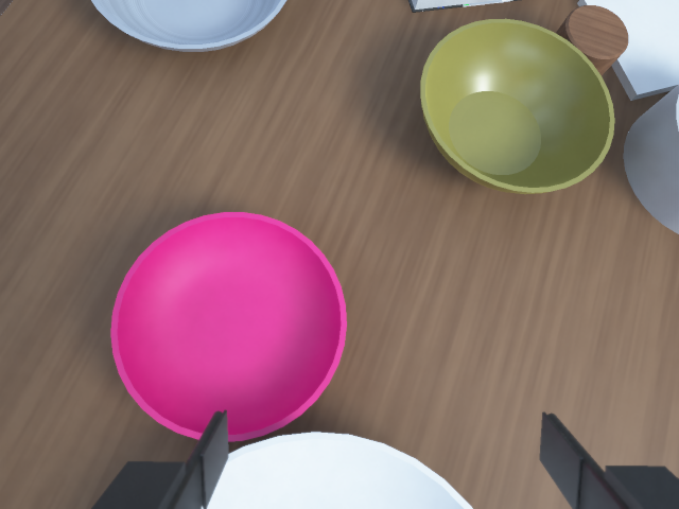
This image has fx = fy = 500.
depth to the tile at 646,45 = 36.1 centimeters.
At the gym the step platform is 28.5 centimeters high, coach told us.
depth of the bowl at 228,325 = 27.3 centimeters.
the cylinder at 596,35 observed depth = 31.6 centimeters.
